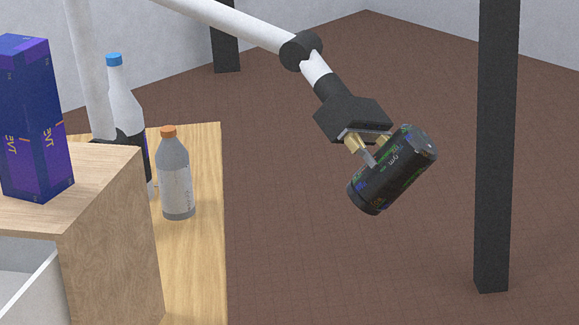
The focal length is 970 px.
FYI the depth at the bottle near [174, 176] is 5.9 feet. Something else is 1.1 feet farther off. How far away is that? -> 7 feet
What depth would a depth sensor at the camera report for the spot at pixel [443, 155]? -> 12.9 feet
